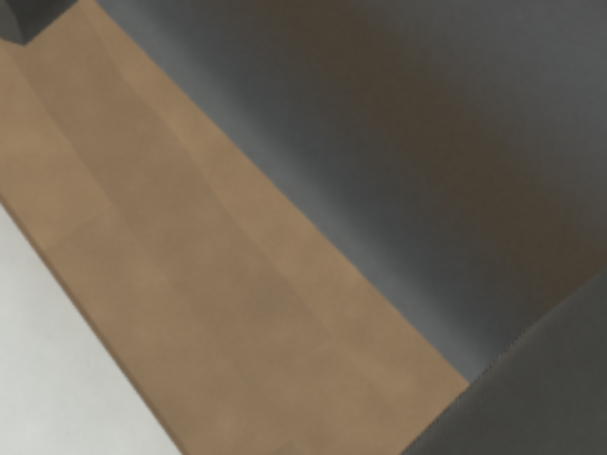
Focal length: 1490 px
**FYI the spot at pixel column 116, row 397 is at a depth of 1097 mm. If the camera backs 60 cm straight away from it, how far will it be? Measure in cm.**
169.7

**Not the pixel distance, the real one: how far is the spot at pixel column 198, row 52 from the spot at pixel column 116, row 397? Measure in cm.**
87.7

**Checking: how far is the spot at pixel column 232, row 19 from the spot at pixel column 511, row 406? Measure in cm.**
9.5

